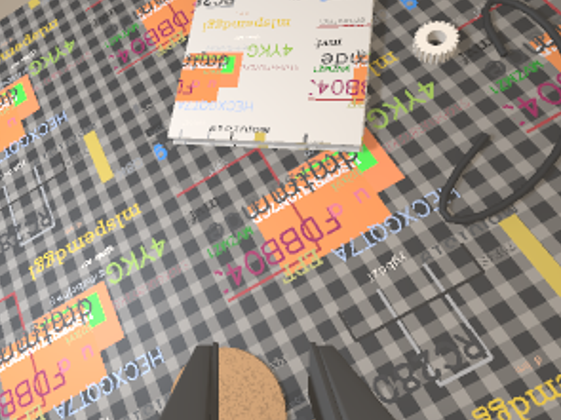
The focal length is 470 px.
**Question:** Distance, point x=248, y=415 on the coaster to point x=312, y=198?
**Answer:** A straight line from point x=248, y=415 on the coaster to point x=312, y=198 would be 165 mm long.

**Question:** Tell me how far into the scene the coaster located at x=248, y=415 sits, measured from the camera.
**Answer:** Relative to the camera, the coaster located at x=248, y=415 sits at a depth of 339 mm.

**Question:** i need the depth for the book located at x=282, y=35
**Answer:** The book located at x=282, y=35 is at a depth of 409 mm.

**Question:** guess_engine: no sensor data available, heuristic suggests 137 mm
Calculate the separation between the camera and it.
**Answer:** In camera coordinates, the book located at x=282, y=35 has a depth of 409 mm.

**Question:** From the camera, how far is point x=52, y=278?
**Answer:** The camera sees point x=52, y=278 at a depth of 394 mm.

